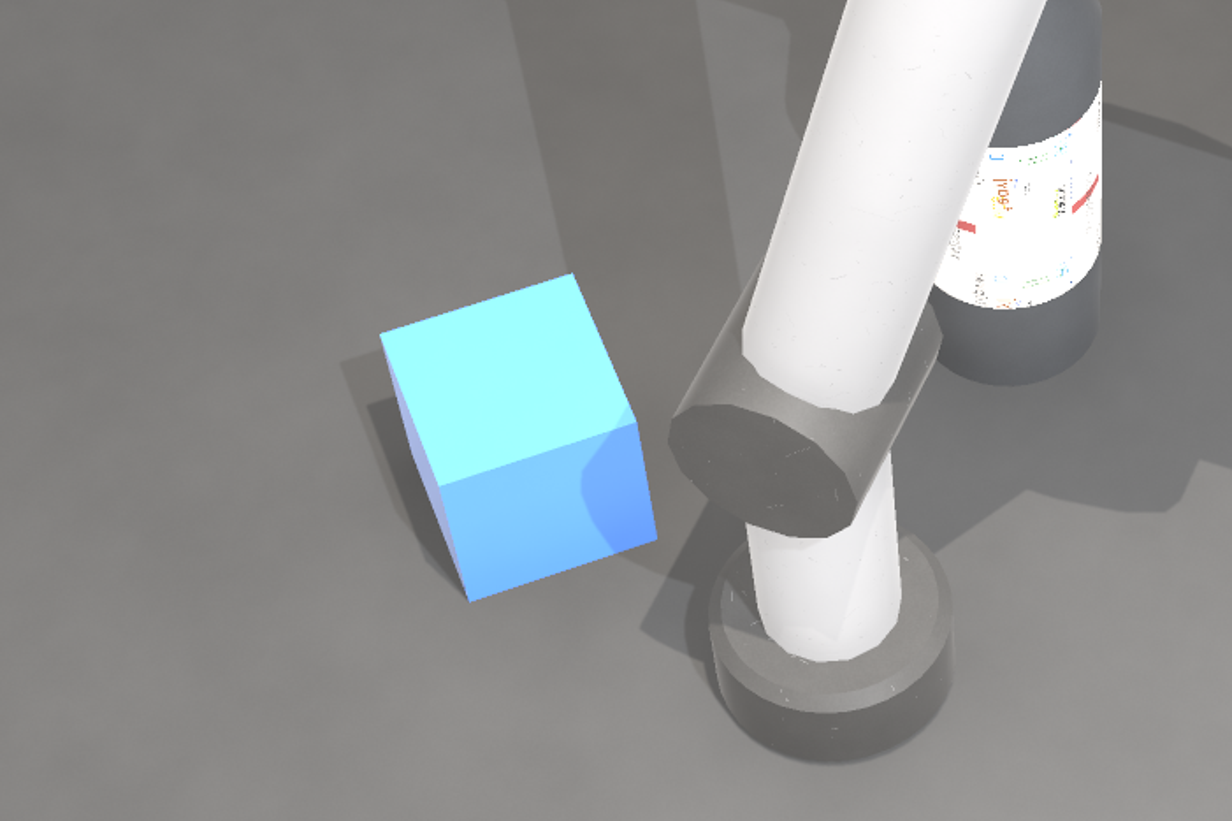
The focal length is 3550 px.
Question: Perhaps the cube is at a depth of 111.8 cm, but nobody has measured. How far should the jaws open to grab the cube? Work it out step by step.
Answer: Depth ≈ 105.2 cm
Endpoints: (419, 469), (626, 400)
Span in the image = √((626 - 419)² + (469 - 400)²) = 218 px
True span = depth × span in the image / focal length = 105.2 × 218 / 3550 = 6.5 cm
